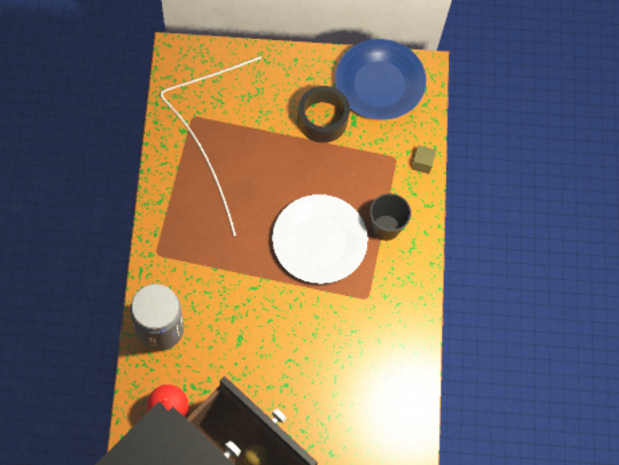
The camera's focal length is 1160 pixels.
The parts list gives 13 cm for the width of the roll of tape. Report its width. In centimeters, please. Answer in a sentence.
For the roll of tape, the width is 13 cm.

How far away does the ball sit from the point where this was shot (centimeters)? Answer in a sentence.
The camera sees the ball at a depth of 267 cm.

